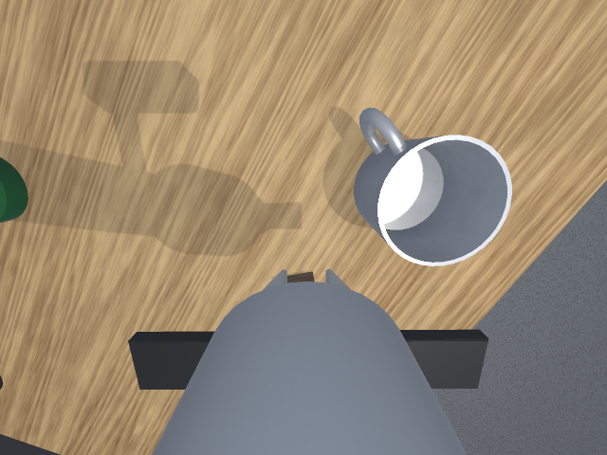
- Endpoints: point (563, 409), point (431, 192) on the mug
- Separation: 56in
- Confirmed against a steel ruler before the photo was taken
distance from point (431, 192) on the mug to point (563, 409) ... 56in
